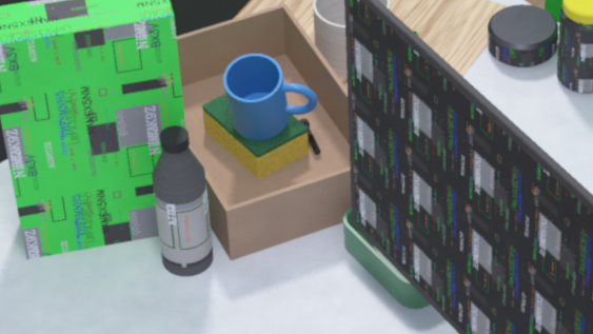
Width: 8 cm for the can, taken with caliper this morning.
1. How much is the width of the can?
8 cm
